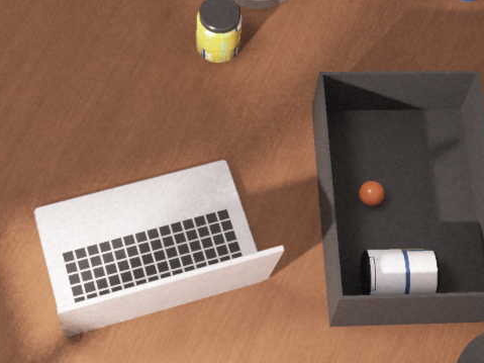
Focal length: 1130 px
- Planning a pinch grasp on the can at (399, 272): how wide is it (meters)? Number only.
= 0.06
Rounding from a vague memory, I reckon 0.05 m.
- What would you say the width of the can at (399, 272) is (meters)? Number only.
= 0.06
